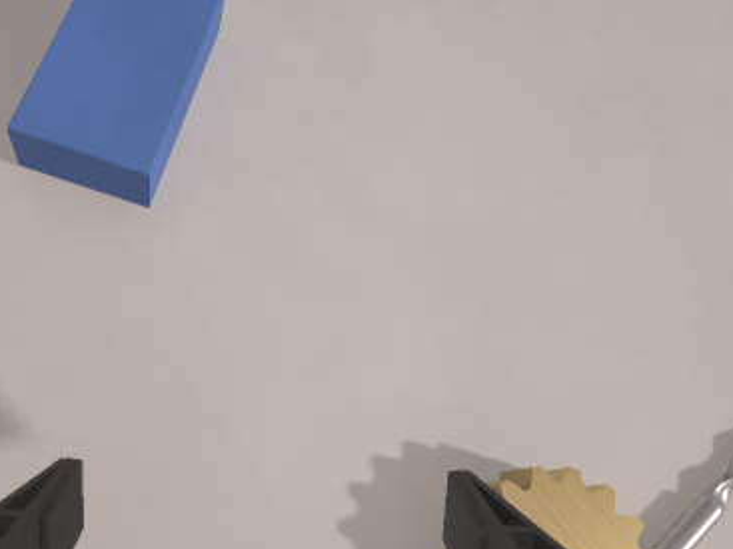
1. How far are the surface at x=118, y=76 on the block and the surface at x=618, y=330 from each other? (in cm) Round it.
18 centimeters.
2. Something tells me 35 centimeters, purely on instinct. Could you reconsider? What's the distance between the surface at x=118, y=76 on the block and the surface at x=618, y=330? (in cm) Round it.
18 centimeters.
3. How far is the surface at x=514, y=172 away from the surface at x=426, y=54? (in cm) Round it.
6 centimeters.
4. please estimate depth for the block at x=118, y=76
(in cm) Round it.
19 centimeters.
